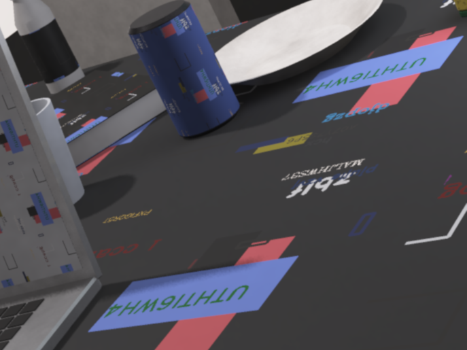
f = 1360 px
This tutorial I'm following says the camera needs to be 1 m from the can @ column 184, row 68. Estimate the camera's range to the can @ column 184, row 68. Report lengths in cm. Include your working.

True span ~ 13.2 cm
Opposite edges: (154, 8), (215, 130)
Span in pixels = sqrt((215 - 154)**2 + (130 - 8)**2) = 136 px
Distance = focal length * true span / span in pixels = 1360 * 13.2 / 136 = 132.0 cm
